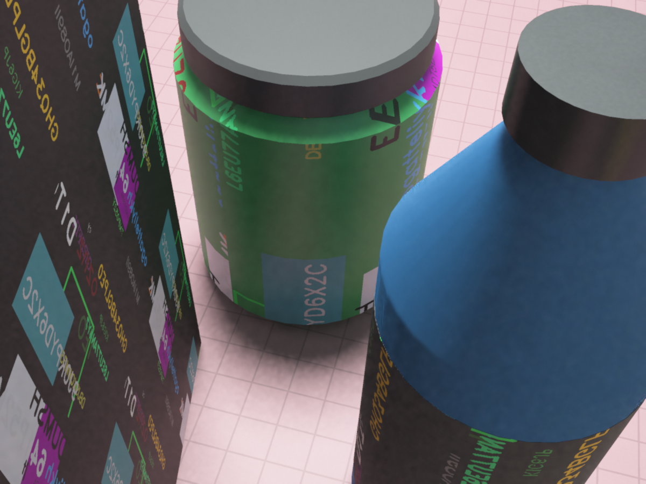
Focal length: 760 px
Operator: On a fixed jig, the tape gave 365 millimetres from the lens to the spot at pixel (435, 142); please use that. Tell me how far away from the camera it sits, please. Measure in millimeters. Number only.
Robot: 365
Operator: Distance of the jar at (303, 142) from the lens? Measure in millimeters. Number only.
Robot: 217
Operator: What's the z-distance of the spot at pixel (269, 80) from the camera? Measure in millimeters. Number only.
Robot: 207
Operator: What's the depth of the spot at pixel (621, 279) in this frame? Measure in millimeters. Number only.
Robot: 134
